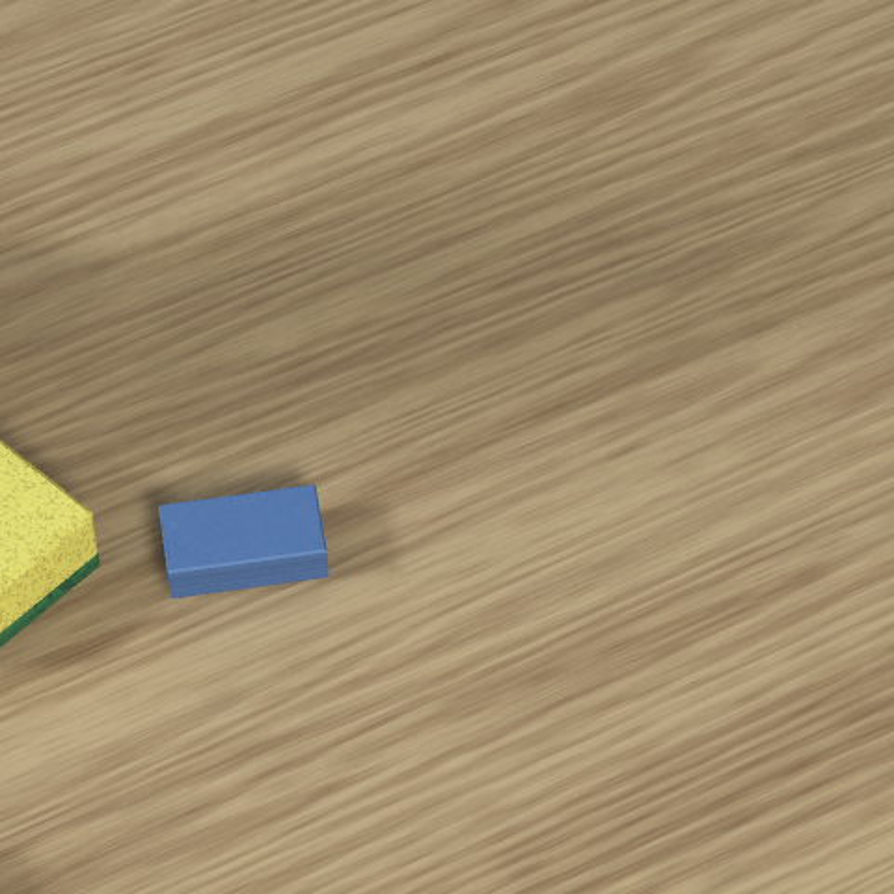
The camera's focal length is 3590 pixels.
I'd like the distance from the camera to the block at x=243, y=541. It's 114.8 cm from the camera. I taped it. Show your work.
Distance = 114.8 cm (as stated)
Answer: 114.8 cm
